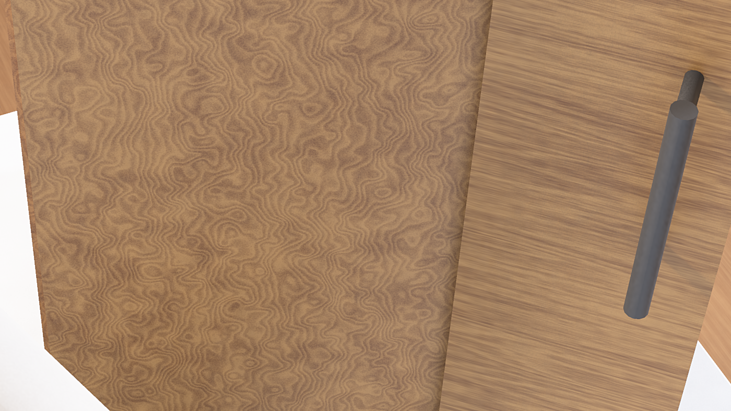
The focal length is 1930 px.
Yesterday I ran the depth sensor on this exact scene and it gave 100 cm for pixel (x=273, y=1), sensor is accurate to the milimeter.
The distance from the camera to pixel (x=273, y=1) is 100 cm.
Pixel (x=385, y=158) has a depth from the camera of 109.2 cm.
